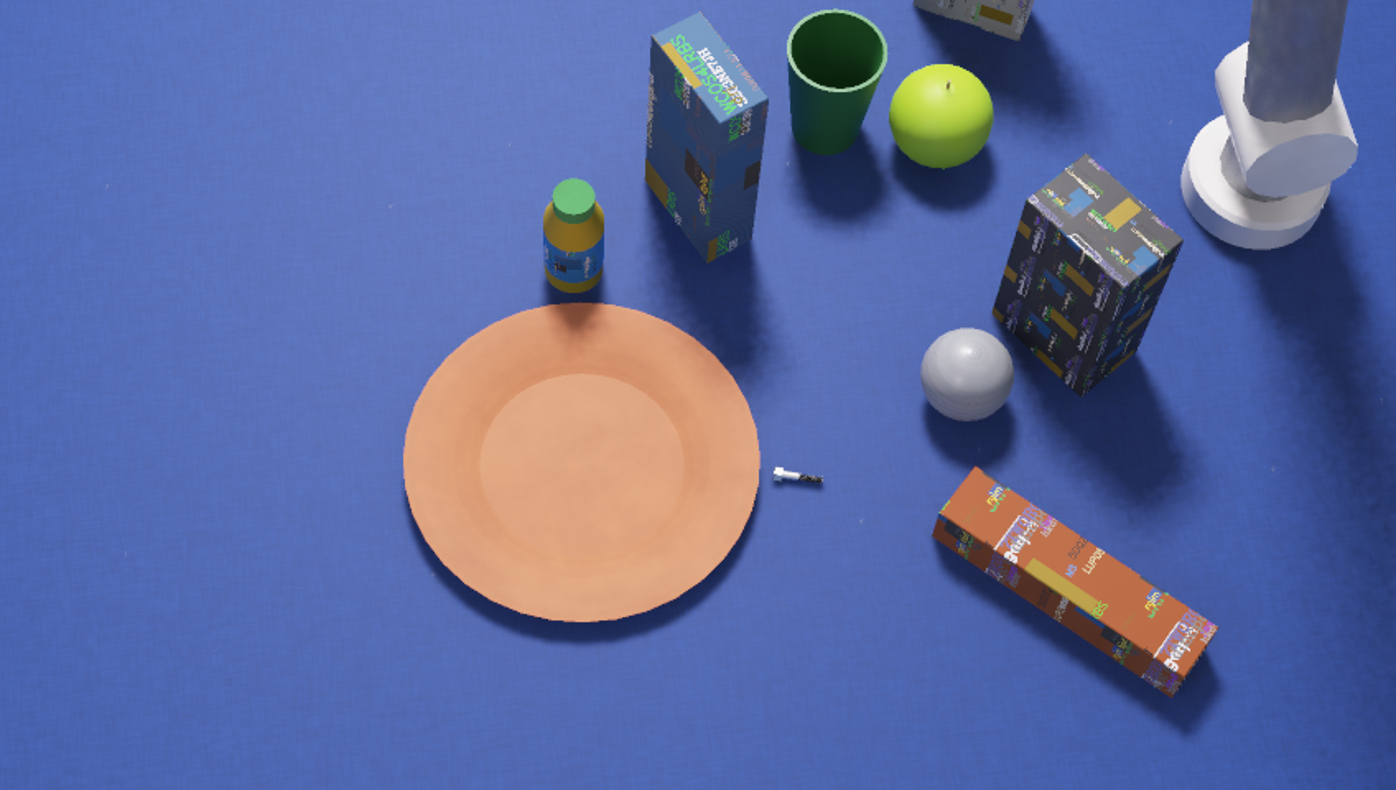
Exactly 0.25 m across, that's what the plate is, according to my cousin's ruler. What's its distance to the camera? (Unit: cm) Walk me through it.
True size = 25.0 cm (from the question)
Edges: (404, 462), (758, 462)
Apparent size = 758 - 404 = 354 px
Focal length ≈ 2410 px
Depth = focal length * true size / apparent size = 2410 * 25.0 / 354 = 170.2 cm
